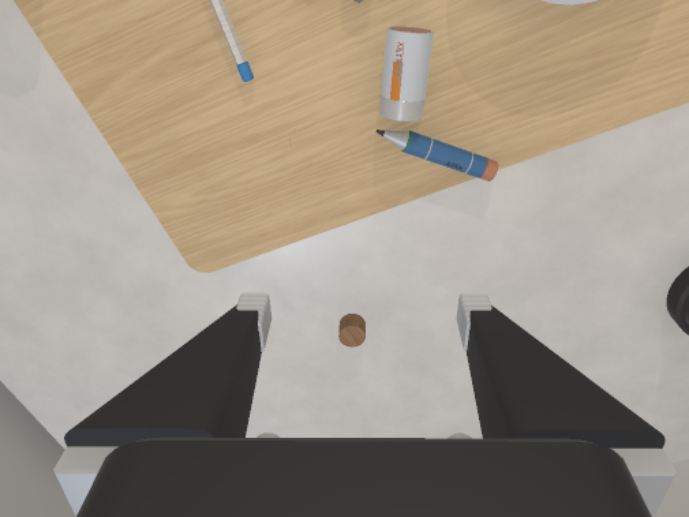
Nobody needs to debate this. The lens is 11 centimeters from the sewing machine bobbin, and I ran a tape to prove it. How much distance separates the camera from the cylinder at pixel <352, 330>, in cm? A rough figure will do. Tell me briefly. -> 49 centimeters.
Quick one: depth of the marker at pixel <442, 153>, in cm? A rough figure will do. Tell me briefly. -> It's roughly 40 centimeters from the lens.
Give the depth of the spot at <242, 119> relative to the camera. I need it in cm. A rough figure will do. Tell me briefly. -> Around 41 centimeters.
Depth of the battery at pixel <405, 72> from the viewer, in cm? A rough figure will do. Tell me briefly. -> 36 centimeters.
